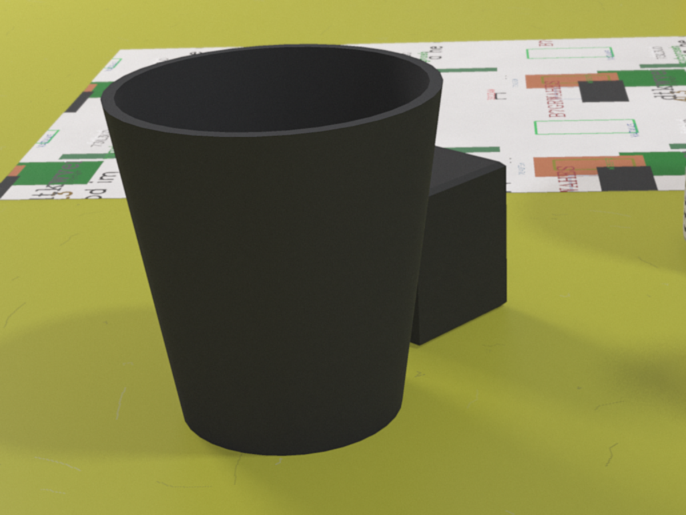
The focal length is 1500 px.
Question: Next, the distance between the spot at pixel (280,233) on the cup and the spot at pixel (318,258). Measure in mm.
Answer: 10 millimetres

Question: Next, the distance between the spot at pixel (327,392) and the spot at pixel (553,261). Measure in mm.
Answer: 130 millimetres

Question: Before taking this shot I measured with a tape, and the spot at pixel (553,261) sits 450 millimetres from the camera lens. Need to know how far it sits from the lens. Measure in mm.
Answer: 450 millimetres

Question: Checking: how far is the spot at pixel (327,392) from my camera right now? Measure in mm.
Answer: 341 millimetres

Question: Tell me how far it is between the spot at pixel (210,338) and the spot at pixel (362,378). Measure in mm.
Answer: 36 millimetres

